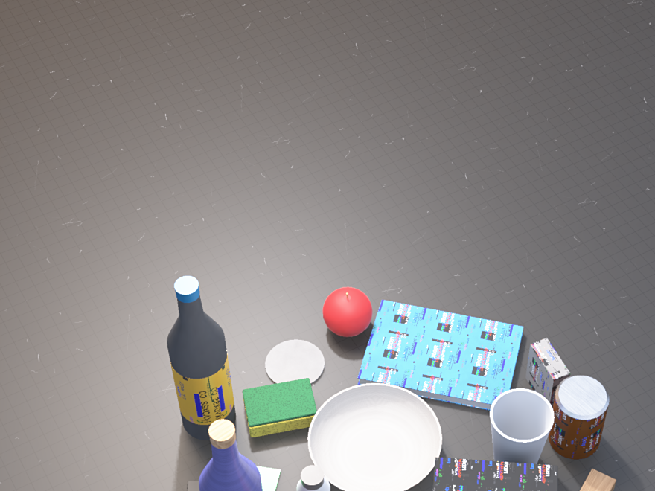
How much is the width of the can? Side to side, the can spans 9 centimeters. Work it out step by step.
Actual size = 9.0 cm (given)
There's nothing to calculate: the width is 9.0 cm.
